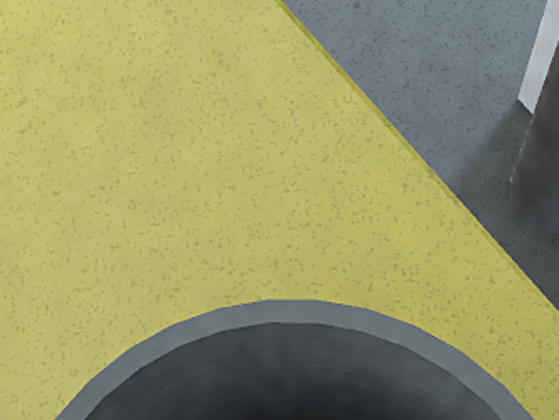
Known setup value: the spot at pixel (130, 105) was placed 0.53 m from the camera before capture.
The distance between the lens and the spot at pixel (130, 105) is 0.53 m.
